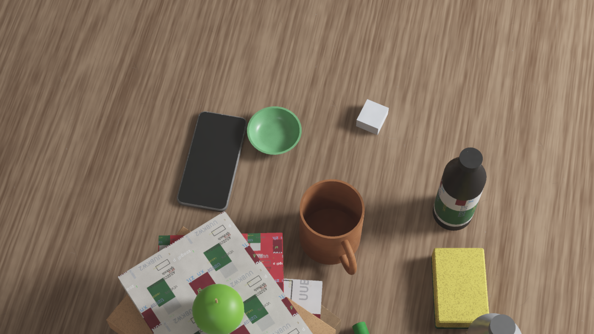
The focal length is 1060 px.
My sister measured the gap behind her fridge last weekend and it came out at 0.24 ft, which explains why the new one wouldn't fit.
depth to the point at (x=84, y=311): 4.7 ft
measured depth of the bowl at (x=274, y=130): 5.1 ft
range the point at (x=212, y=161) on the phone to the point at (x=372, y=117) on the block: 0.8 ft
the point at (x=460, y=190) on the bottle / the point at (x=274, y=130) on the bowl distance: 1 ft
